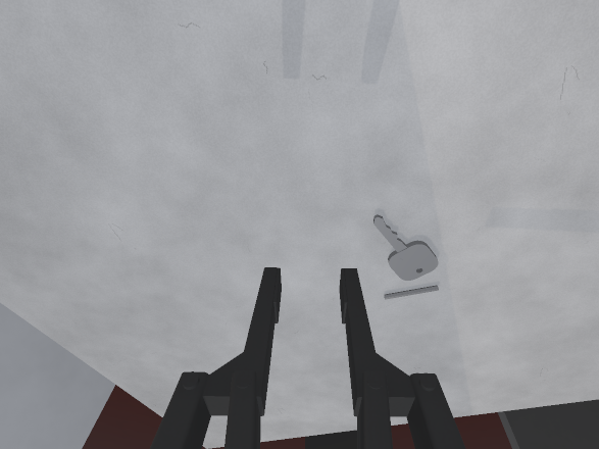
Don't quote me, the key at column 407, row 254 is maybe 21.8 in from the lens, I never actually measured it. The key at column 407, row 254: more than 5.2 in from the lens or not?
yes
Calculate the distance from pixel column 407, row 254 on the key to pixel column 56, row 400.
21.5 in
